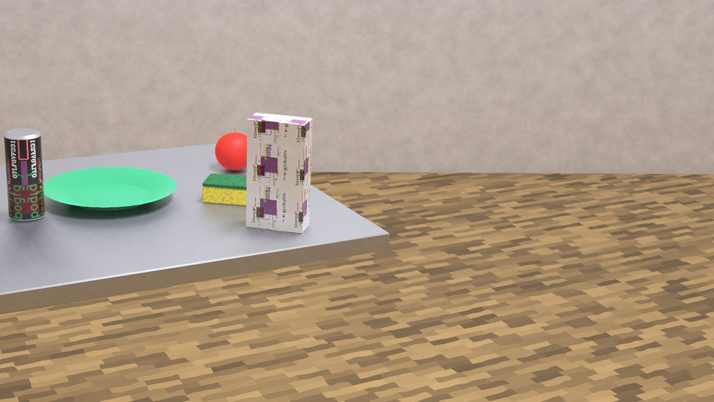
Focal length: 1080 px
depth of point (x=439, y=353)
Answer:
2.89 meters
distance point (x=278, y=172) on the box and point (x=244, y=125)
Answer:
2.74 meters
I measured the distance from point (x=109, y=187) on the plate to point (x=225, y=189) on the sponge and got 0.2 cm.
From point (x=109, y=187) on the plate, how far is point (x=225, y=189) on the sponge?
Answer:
0.2 cm can't be right. It looks like about 0.2 meters.
